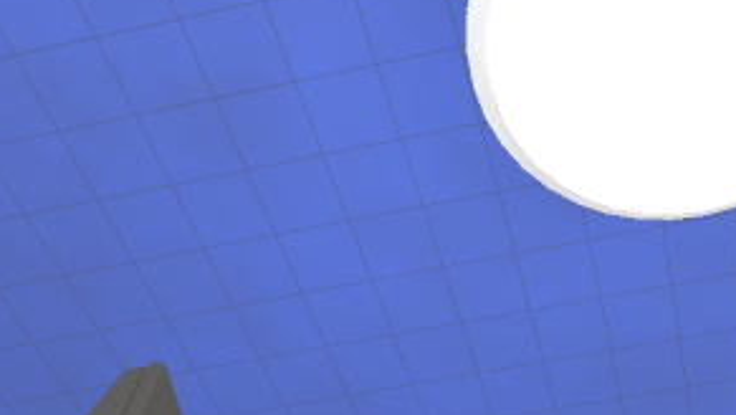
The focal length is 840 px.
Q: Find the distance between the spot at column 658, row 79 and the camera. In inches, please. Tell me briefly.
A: 6.3 inches from the camera.
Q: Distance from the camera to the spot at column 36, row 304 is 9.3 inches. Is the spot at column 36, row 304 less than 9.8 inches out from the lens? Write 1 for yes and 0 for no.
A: 1
